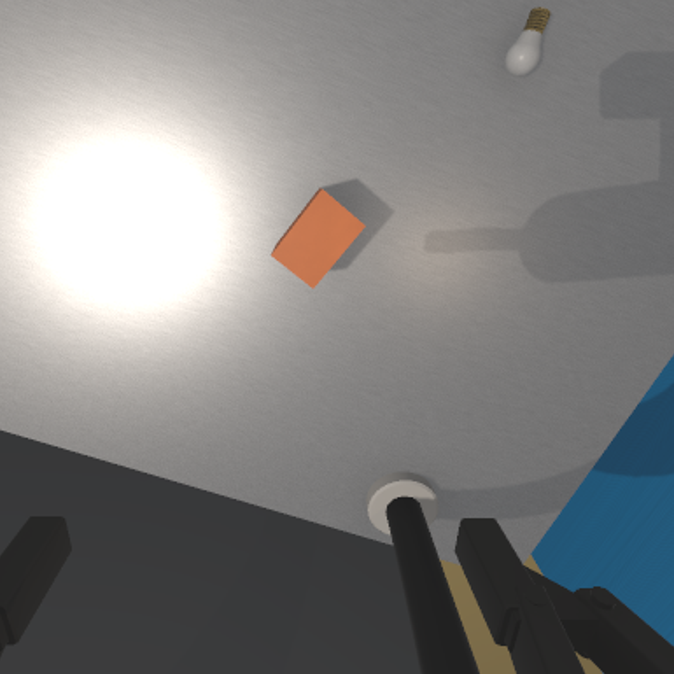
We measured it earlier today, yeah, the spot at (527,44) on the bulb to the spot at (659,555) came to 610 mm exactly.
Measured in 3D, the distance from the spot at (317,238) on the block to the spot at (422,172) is 147 mm.
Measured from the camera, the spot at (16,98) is 395 mm away.
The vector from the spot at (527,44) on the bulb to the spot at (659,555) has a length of 610 mm.
